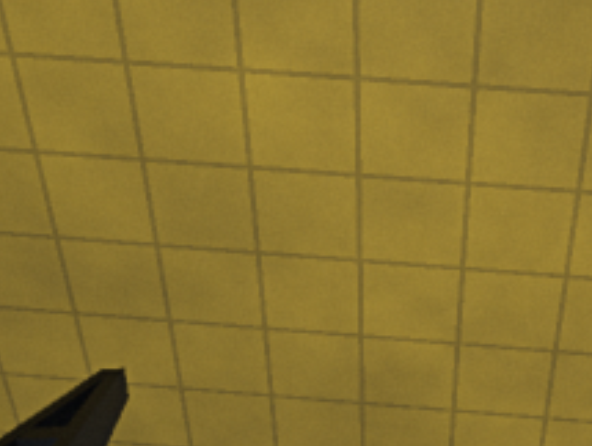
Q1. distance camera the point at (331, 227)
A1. 0.254 m.

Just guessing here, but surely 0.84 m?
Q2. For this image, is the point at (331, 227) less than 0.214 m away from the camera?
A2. No.

